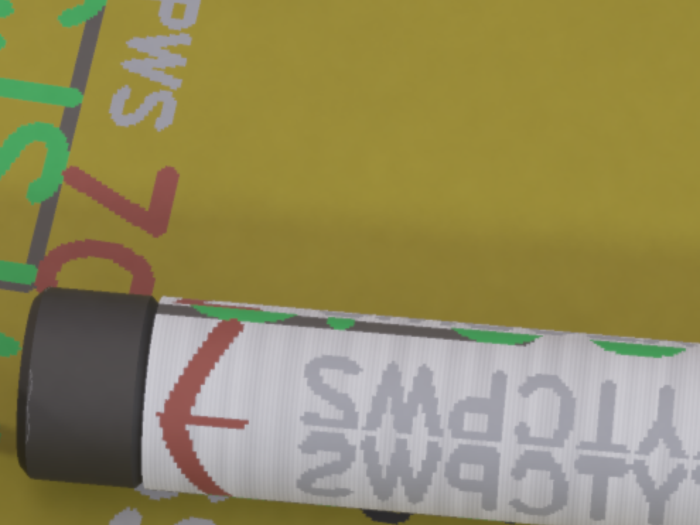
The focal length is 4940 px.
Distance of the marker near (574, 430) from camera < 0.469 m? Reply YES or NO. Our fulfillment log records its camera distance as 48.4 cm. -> NO
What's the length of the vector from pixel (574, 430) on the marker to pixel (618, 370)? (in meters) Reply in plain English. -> Straight line: 0.008 m.
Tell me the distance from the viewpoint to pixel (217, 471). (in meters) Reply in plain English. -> That's 0.489 m.
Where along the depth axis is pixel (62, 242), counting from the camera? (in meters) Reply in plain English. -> The depth is 0.517 m.
